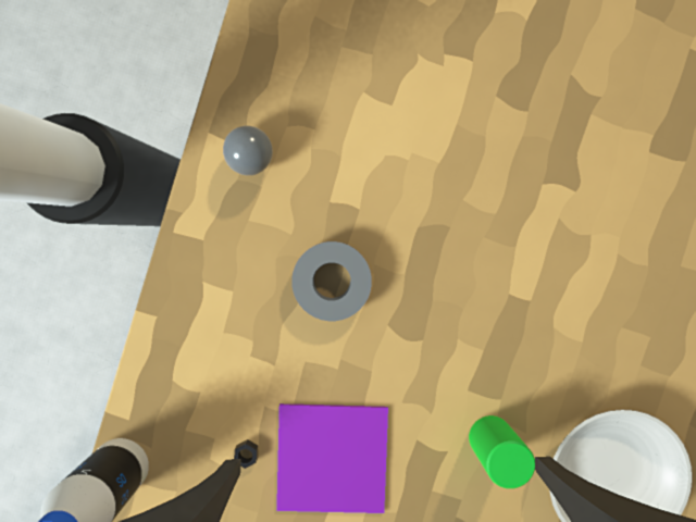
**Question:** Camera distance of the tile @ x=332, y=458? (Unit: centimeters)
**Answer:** 44.3

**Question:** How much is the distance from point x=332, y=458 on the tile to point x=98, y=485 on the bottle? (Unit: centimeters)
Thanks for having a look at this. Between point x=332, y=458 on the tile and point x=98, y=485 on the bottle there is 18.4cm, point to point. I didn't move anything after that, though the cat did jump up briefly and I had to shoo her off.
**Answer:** 18.4

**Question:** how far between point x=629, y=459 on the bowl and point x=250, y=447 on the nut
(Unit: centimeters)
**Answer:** 33.2

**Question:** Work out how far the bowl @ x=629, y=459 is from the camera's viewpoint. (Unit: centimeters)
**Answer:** 44.6

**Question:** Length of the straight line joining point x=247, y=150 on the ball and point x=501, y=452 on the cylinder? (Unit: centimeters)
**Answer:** 30.5

